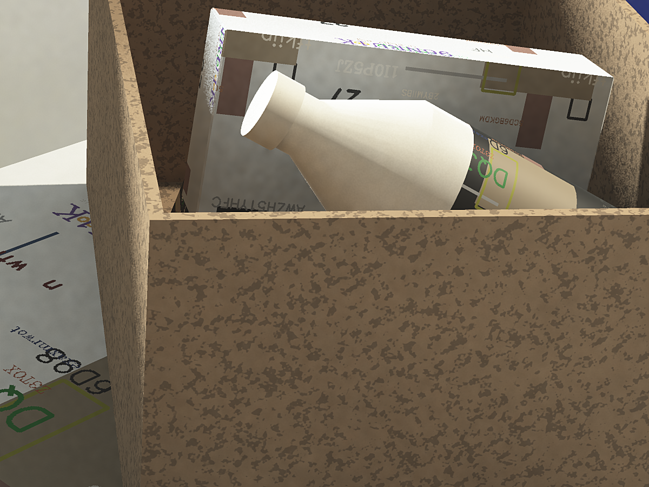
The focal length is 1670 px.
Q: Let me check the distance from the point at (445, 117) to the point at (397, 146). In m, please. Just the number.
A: 0.029
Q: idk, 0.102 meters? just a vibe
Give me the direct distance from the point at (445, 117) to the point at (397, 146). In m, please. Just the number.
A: 0.029
